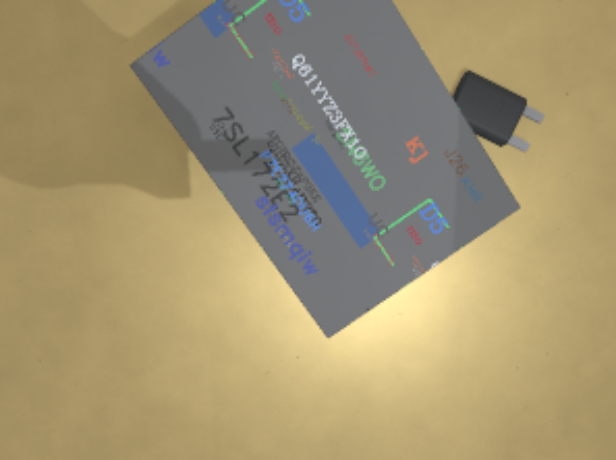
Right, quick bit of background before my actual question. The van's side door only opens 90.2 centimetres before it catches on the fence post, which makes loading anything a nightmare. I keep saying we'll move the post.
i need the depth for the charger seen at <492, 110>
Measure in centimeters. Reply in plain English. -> The z-distance from the camera to the charger seen at <492, 110> is 46 centimetres.
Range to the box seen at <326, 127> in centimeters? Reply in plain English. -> Relative to the camera, the box seen at <326, 127> sits at a depth of 39.9 centimetres.
